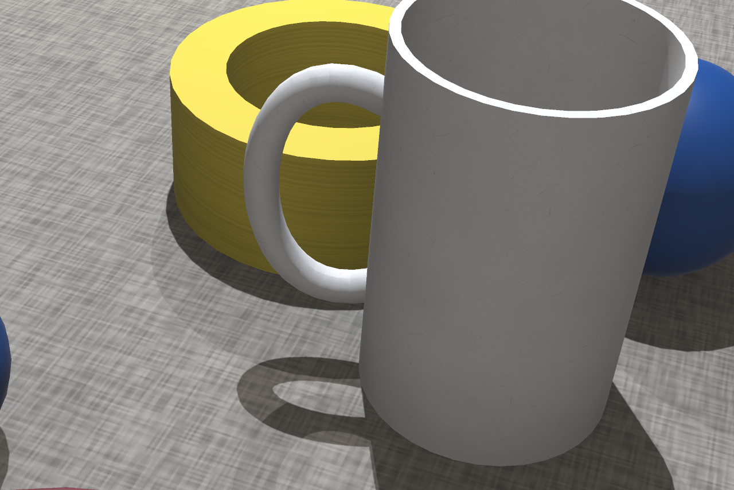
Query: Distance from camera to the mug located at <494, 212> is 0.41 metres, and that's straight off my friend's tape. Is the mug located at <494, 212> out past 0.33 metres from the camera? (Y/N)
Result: Y
